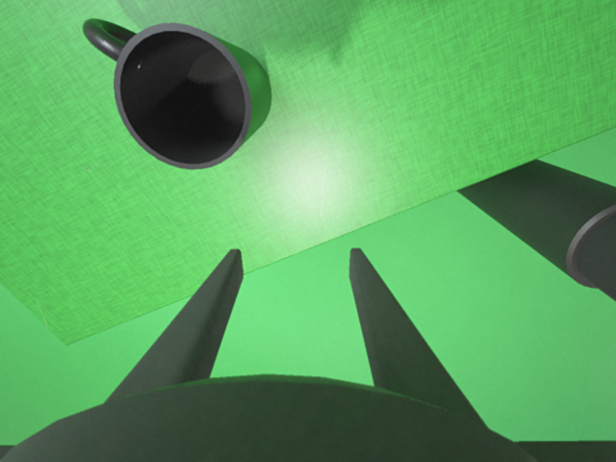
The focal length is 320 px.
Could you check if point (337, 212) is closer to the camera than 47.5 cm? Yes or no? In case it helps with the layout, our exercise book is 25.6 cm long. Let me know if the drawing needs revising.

yes

